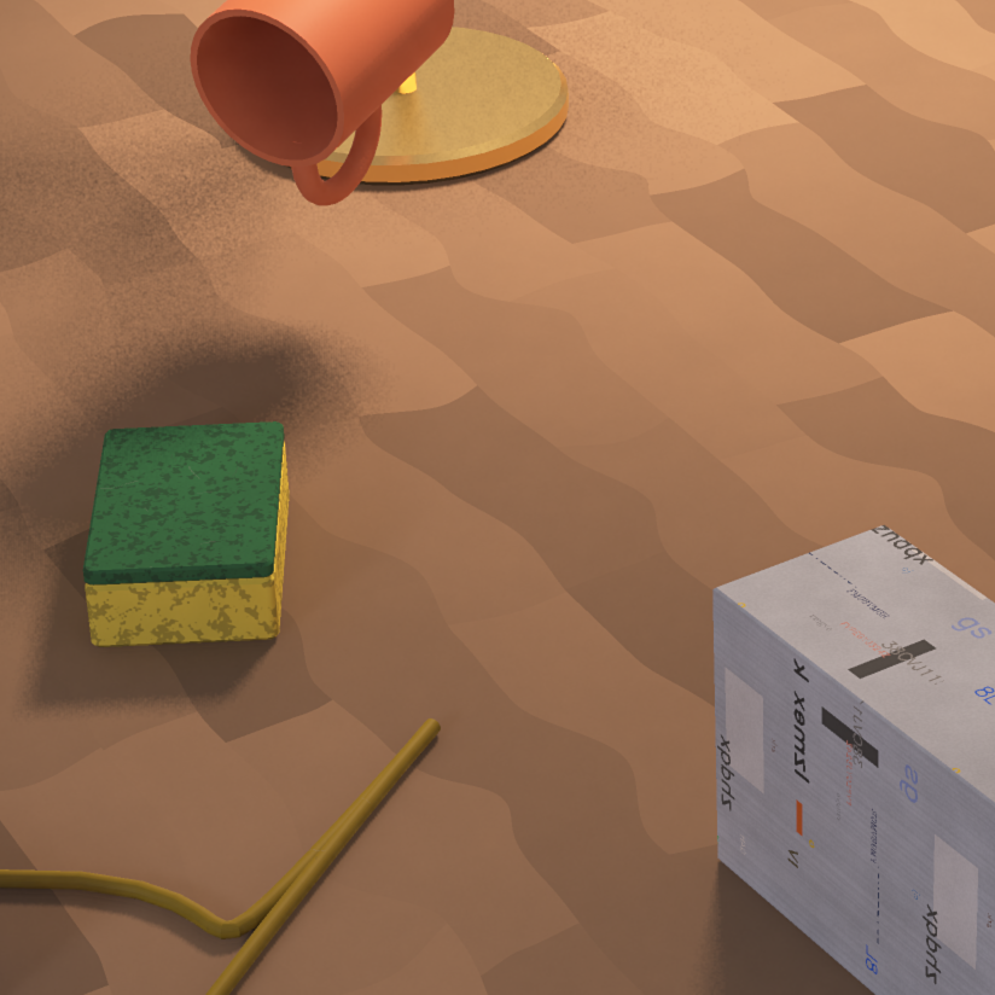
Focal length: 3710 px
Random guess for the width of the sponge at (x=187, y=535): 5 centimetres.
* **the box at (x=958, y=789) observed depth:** 103.6 centimetres
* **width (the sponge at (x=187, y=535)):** 7 centimetres
